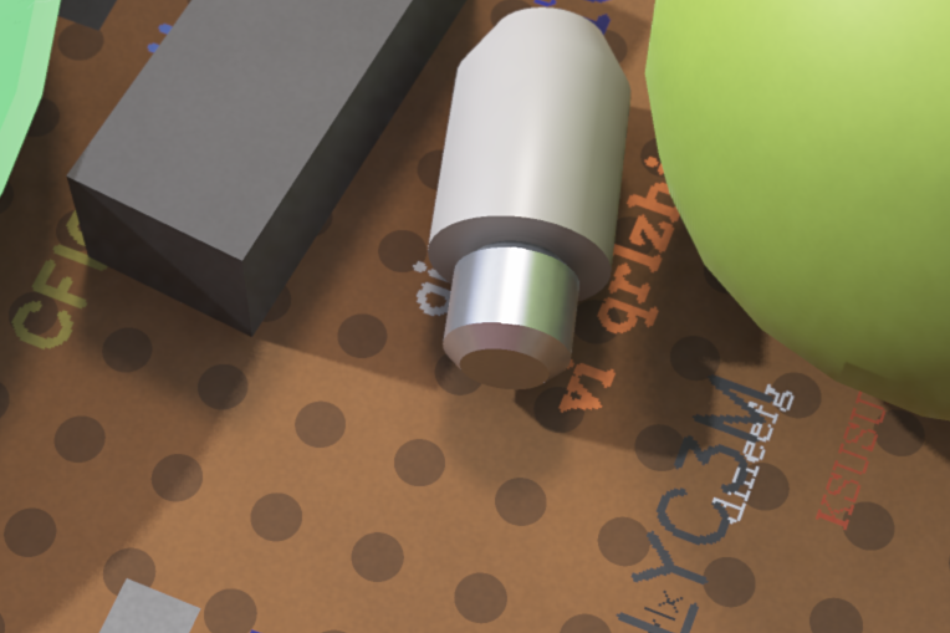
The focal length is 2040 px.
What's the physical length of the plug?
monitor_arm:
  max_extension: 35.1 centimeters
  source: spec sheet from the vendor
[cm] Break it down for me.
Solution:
Depth ≈ 24.0 cm
Edges: (501, 388), (555, 9)
Size in pixels = √((555 − 501)² + (388 − 9)²) = 383 px
Real size = depth × size in pixels / focal length = 24.0 × 383 / 2040 = 4.5 cm
